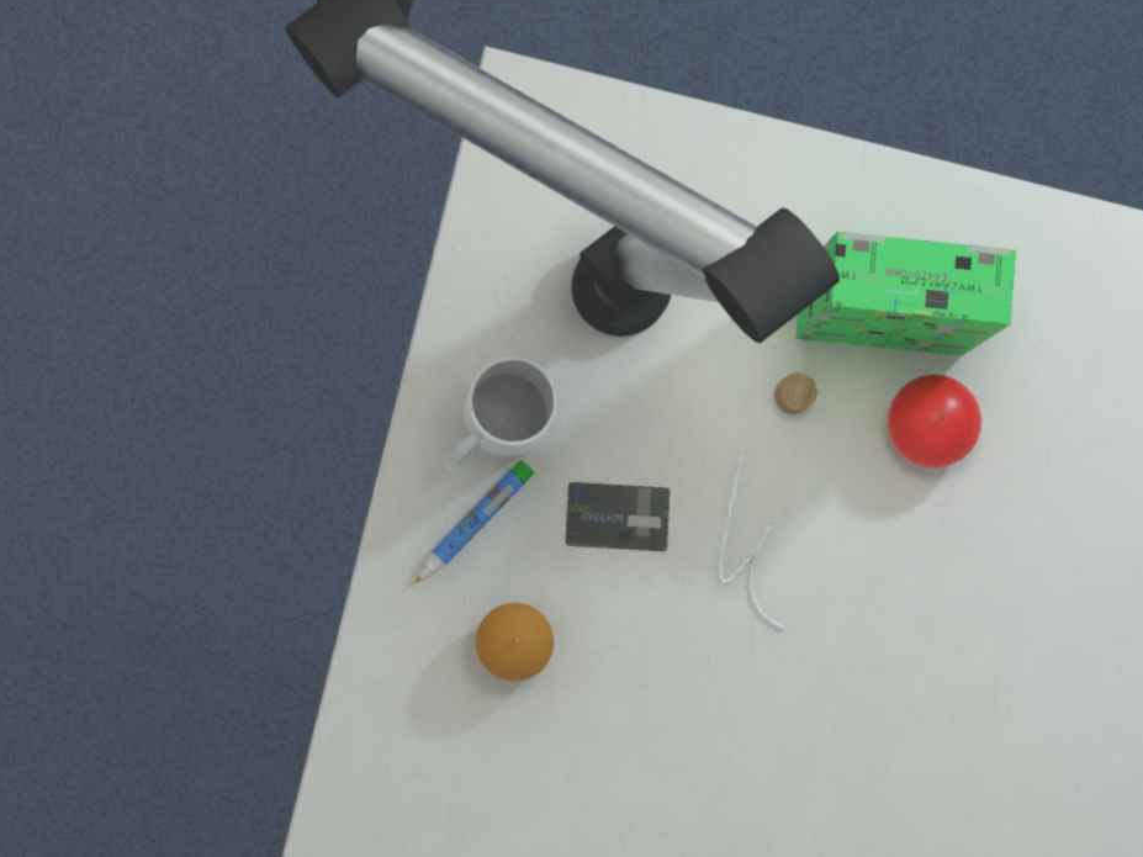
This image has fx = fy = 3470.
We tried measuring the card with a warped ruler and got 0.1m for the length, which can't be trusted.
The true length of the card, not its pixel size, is 0.08m.
